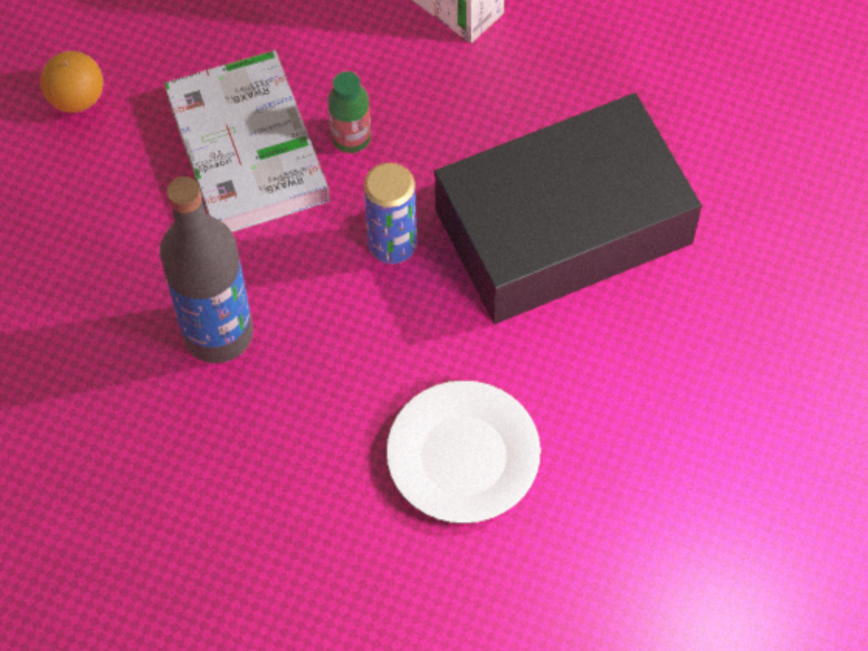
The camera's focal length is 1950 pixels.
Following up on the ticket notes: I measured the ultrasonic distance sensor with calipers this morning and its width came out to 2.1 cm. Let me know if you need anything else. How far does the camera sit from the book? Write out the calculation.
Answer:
Real size ~ 13.1 cm
Edge pixels: (191, 161), (302, 122)
Size in pixels = sqrt((302 - 191)**2 + (161 - 122)**2) = 118 px
Distance from the camera = focal length * real size / size in pixels = 1950 * 13.1 / 118 = 216.5 cm
